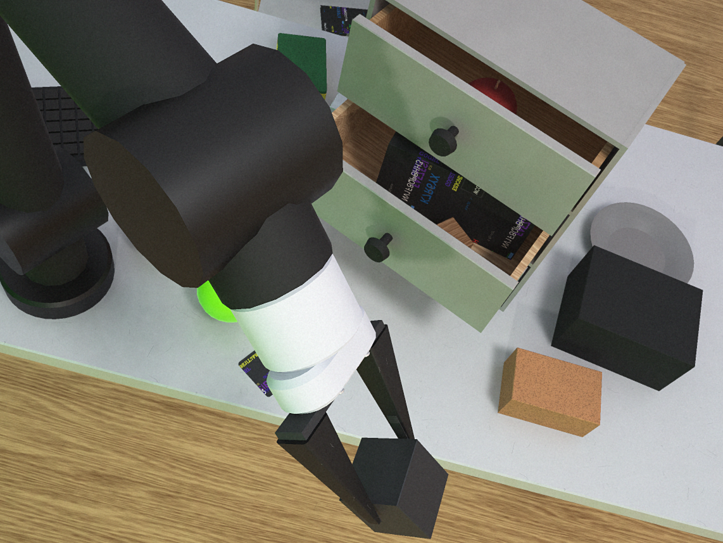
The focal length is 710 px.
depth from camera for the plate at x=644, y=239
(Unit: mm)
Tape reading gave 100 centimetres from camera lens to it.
Seen from the camera, the plate at x=644, y=239 lies at a depth of 1000 mm.
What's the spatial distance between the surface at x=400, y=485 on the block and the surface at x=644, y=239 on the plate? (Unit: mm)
Going straight from the surface at x=400, y=485 on the block to the surface at x=644, y=239 on the plate covers 696 mm.
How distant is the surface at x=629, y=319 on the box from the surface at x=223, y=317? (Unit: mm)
Between the surface at x=629, y=319 on the box and the surface at x=223, y=317, the distance is 468 mm.
